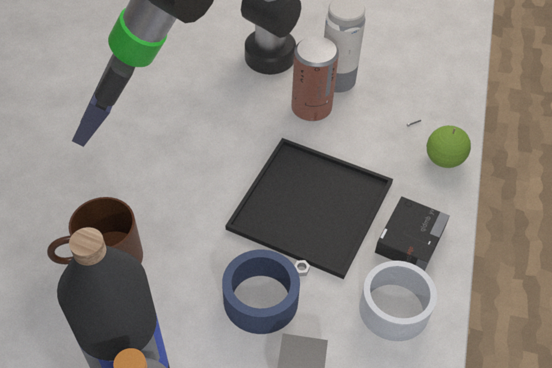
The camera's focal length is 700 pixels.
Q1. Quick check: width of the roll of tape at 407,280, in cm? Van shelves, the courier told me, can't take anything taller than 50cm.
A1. 8.9 centimetres.

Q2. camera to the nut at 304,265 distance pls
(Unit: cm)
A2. 95.5 centimetres.

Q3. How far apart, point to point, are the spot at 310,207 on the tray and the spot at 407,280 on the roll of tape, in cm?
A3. 18 centimetres.

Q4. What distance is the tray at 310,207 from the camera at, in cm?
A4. 101.3 centimetres.

